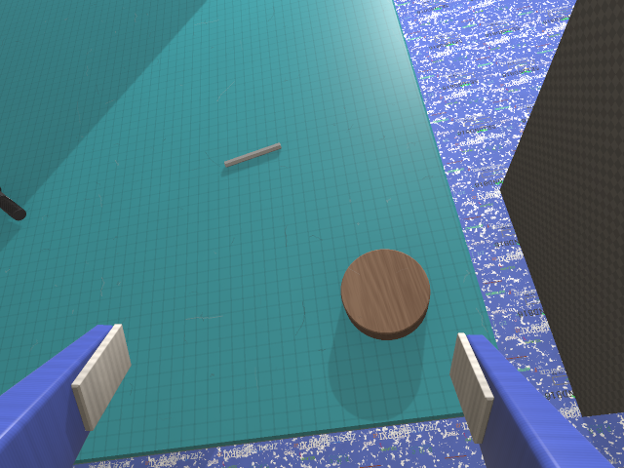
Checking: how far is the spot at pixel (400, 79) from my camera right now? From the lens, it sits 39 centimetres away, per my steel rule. 39 centimetres
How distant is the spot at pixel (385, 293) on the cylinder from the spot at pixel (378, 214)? approx. 7.5 centimetres
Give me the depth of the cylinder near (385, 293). approx. 28.4 centimetres
